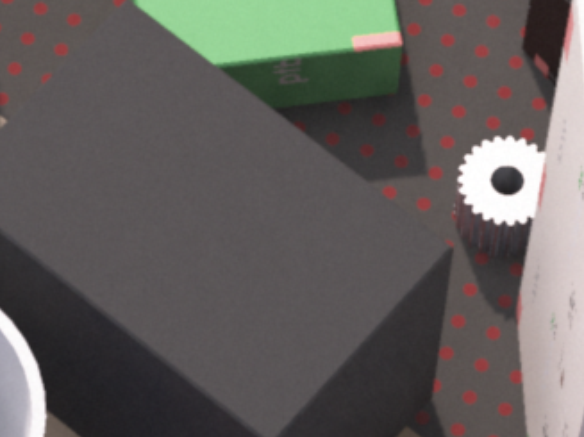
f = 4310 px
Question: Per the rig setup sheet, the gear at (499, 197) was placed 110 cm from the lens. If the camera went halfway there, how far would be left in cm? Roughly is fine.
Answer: 55 cm

